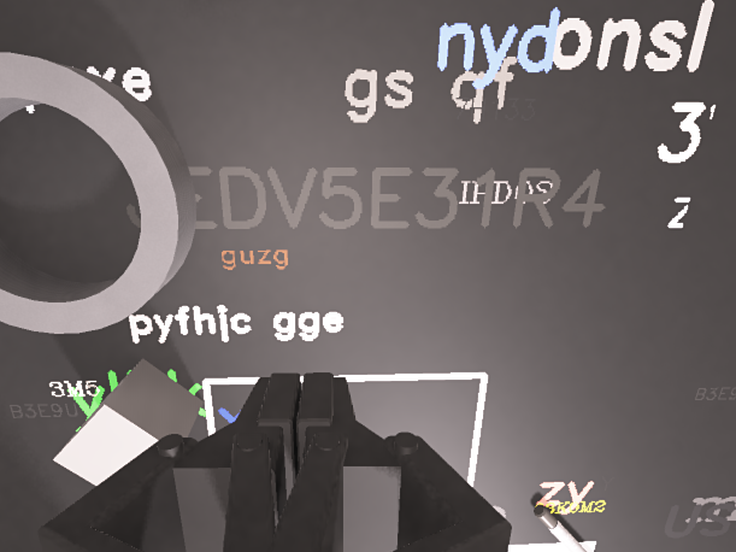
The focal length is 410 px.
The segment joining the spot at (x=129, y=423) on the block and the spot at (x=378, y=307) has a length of 0.119 m.
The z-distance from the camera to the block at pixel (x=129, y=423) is 0.166 m.
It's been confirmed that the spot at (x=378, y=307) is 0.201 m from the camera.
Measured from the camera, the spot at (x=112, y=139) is 0.143 m away.
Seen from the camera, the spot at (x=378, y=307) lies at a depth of 0.201 m.
